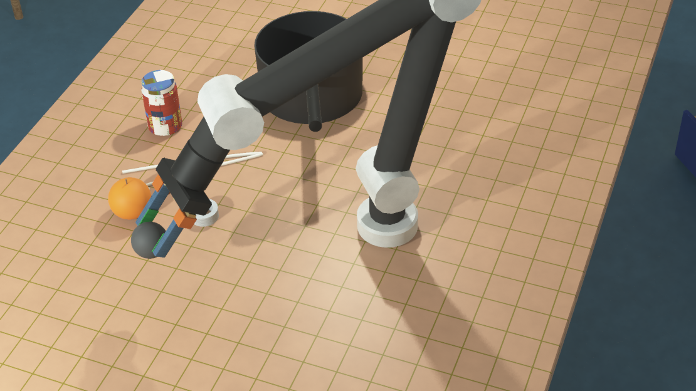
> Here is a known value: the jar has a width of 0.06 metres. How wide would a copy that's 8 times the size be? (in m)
0.48
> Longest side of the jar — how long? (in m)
0.12
